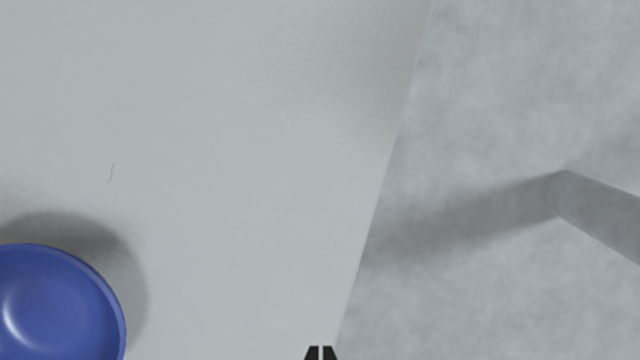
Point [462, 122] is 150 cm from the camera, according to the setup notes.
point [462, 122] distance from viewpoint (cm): 150
